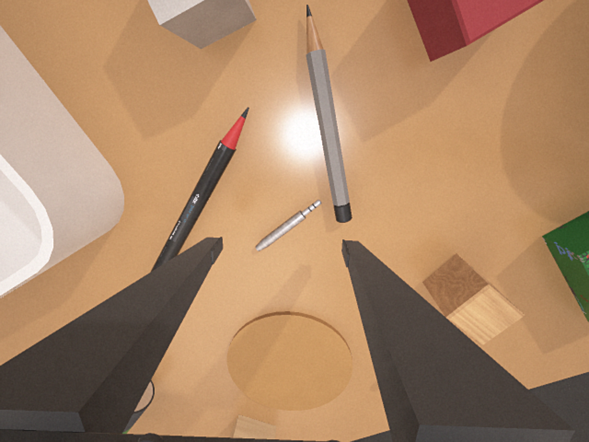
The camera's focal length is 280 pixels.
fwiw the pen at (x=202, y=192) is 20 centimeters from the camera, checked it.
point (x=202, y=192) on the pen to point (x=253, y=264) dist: 7.2 centimeters
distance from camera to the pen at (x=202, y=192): 20 centimeters
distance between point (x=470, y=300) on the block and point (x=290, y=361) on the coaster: 16.1 centimeters
